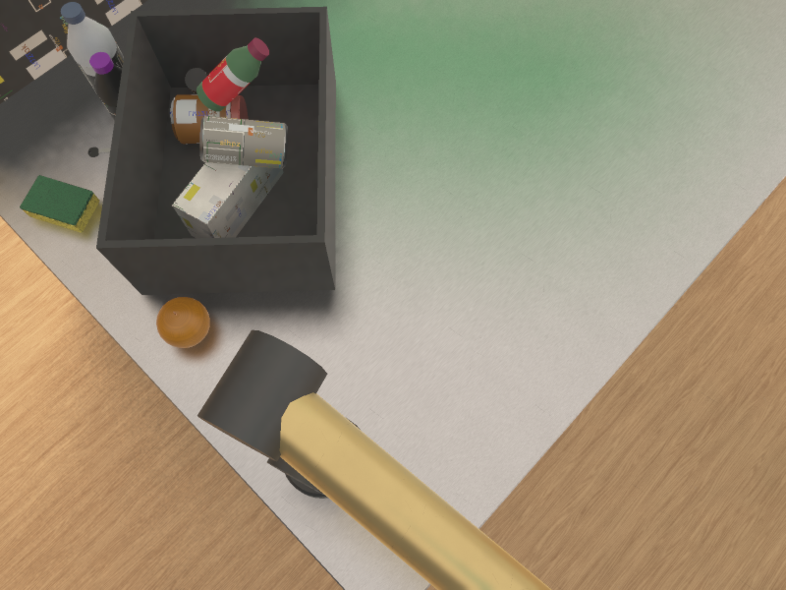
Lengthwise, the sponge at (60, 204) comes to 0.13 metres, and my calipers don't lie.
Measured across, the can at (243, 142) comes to 0.08 metres.
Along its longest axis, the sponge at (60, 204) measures 0.13 metres.
